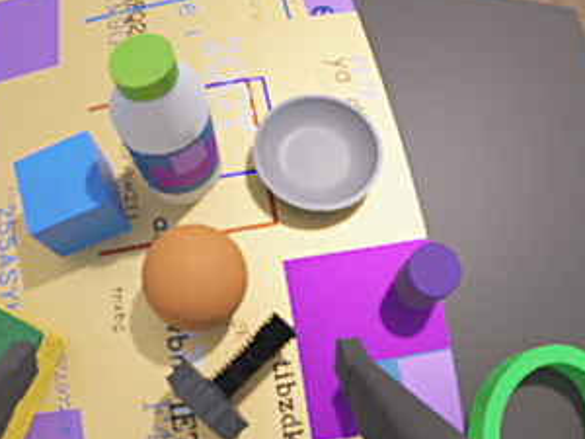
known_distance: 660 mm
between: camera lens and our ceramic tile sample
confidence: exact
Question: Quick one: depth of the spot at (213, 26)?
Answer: Measured from the camera, the spot at (213, 26) is 368 mm away.

